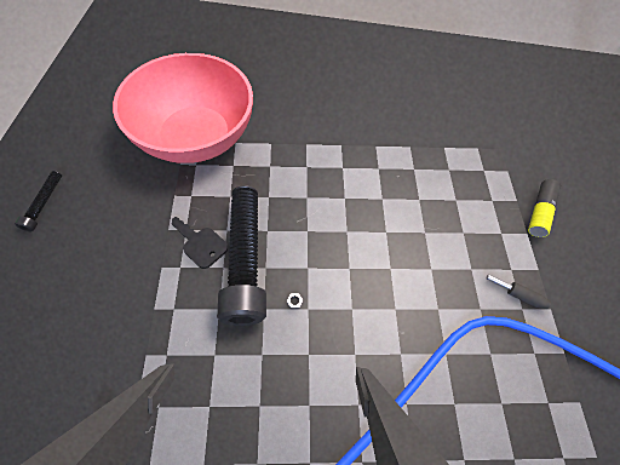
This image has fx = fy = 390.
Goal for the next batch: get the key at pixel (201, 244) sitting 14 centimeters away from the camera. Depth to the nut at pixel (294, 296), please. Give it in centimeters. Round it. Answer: approx. 27 centimeters
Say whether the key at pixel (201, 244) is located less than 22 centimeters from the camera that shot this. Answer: no
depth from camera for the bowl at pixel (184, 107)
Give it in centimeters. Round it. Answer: approx. 34 centimeters
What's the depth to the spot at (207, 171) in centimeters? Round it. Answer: approx. 32 centimeters
